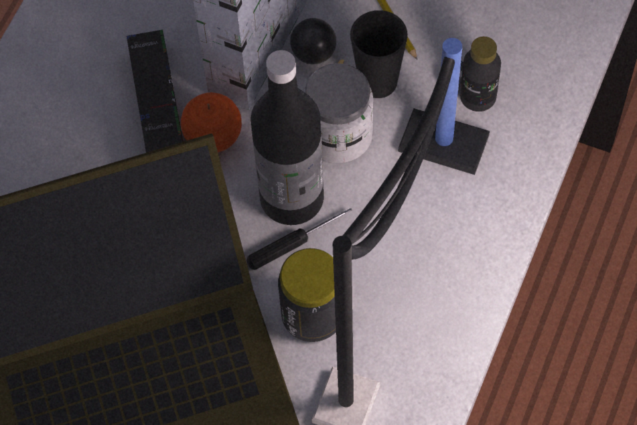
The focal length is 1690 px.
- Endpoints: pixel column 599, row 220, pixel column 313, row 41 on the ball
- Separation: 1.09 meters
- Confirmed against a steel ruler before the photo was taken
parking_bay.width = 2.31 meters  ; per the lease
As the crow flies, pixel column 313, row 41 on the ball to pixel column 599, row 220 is 1.09 meters.
